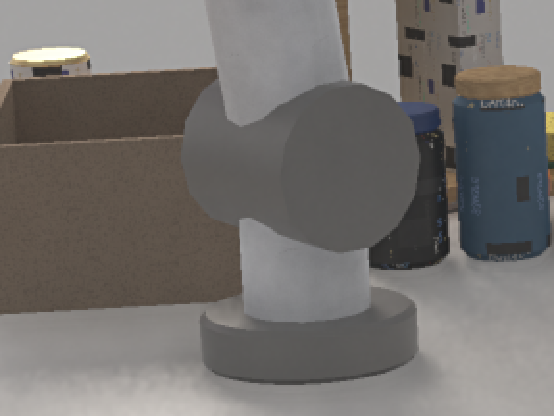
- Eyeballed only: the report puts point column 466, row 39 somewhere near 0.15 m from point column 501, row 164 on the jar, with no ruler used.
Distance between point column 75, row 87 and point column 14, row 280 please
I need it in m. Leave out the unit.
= 0.31
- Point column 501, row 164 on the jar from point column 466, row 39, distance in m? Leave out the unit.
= 0.28
